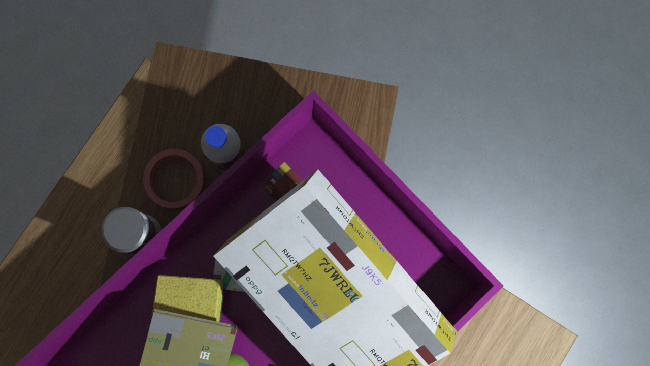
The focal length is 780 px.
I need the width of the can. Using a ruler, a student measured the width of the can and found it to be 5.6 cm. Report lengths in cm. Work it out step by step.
Actual size ≈ 5.6 cm (from the question)
No estimate is needed, so the answer is 5.6 cm.
